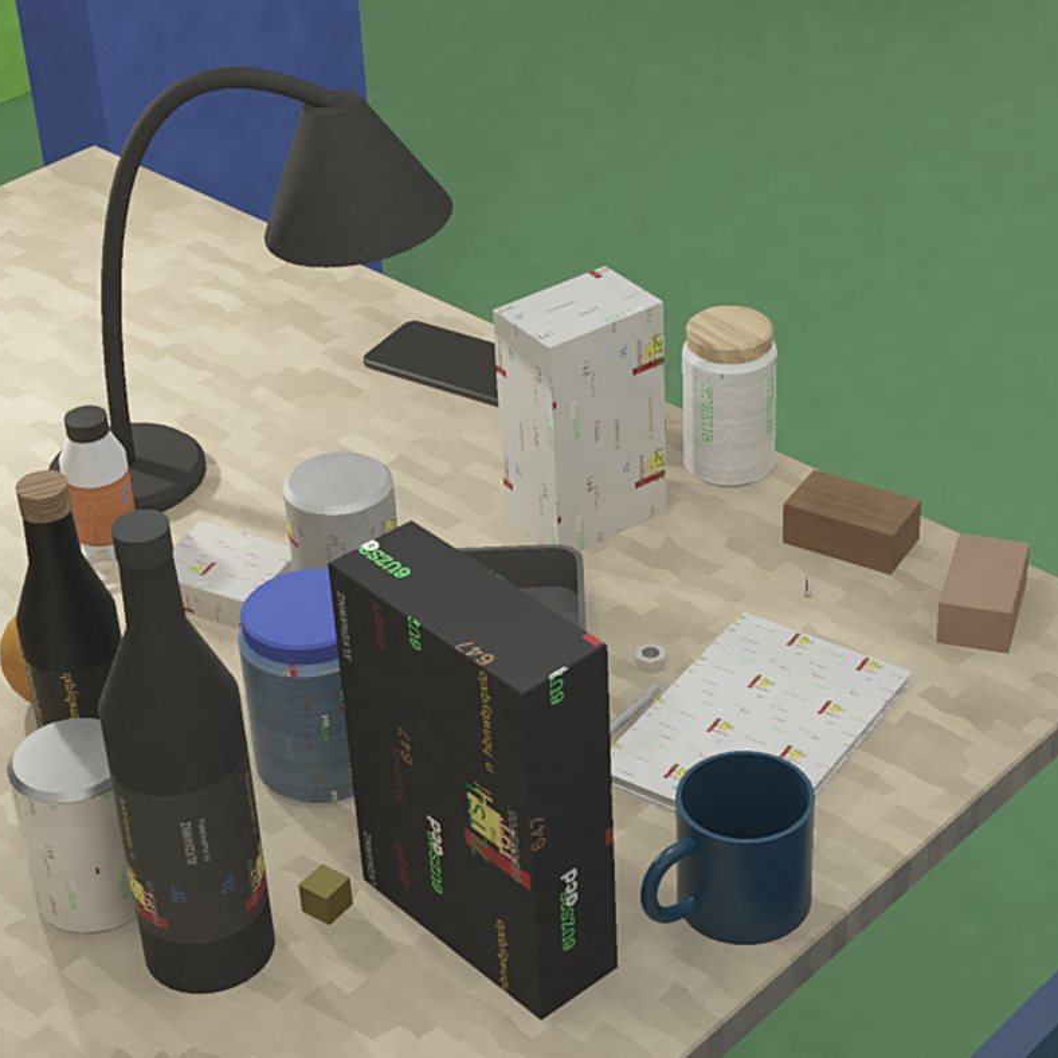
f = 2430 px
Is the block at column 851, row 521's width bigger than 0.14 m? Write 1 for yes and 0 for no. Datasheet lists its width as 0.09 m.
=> 0
